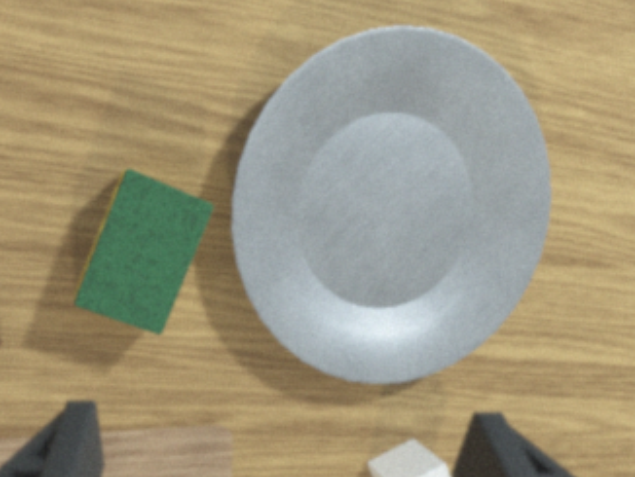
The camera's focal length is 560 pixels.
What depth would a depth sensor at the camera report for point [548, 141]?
about 49.9 centimetres
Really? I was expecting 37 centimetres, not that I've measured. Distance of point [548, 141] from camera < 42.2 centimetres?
no
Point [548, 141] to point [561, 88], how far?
about 4.1 centimetres
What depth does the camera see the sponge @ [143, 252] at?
about 33.9 centimetres
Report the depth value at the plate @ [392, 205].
about 44.3 centimetres
